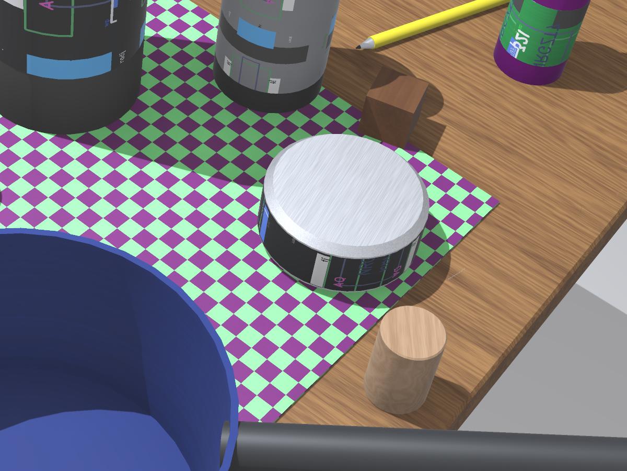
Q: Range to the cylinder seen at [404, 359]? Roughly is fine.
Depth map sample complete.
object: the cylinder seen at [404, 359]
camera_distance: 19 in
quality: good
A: 19 in
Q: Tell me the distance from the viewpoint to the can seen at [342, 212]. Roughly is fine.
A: 21 in
